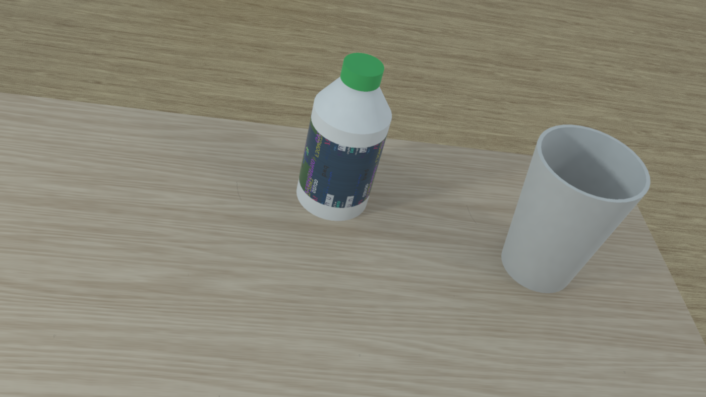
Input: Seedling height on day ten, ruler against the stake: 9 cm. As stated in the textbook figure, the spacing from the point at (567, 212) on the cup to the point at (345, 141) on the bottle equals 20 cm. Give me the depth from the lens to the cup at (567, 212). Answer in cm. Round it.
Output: 61 cm
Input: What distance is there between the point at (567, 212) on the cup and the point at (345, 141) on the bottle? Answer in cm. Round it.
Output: 20 cm
